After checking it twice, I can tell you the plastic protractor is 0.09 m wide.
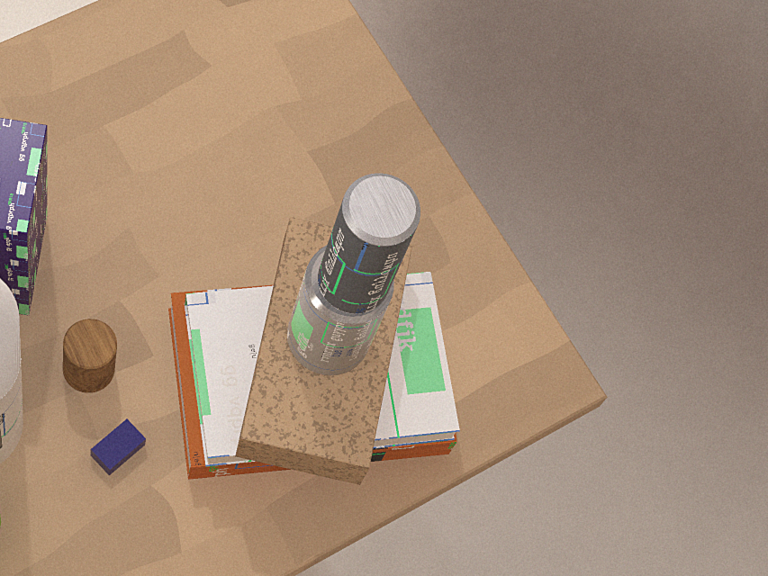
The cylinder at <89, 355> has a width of 0.04 m.
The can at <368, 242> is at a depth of 1.26 m.
